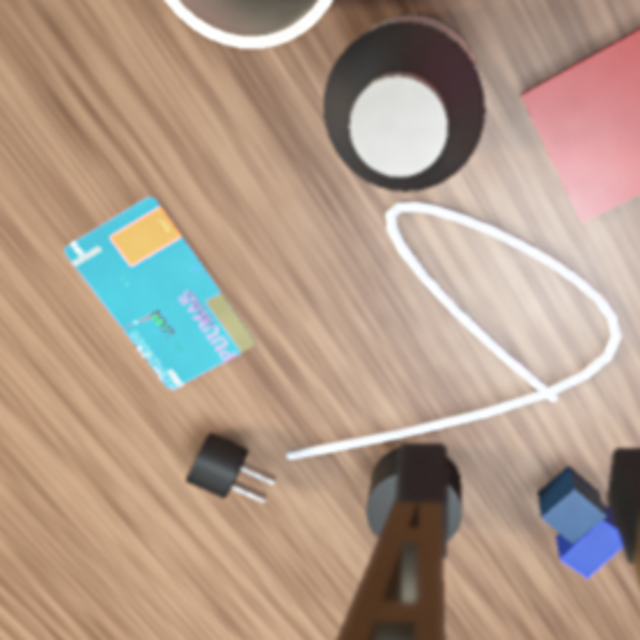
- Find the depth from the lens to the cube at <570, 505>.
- 41.2 cm
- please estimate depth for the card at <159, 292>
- 42.6 cm
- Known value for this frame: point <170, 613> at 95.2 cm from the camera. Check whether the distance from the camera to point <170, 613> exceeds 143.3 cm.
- no
